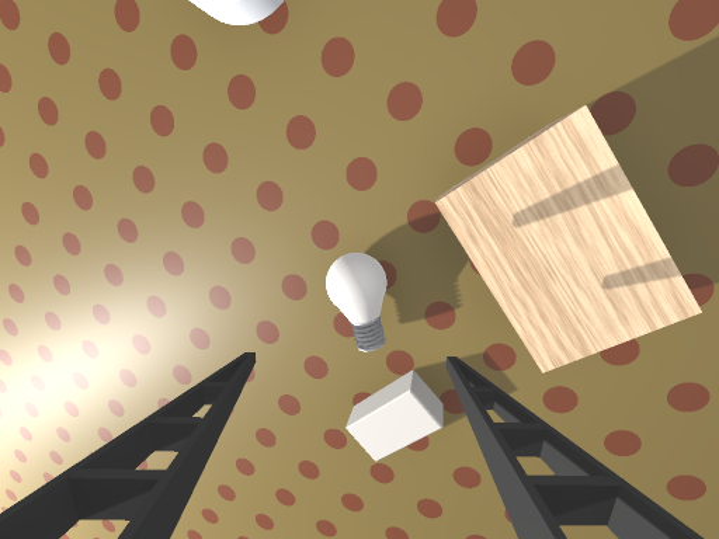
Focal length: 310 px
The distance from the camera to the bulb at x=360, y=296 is 15.4 centimetres.
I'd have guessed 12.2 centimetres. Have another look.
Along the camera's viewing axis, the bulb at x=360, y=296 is 15.4 centimetres out.
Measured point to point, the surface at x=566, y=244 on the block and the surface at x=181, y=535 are 40.7 centimetres apart.
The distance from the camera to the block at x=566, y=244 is 11.9 centimetres.
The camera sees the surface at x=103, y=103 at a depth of 19.6 centimetres.
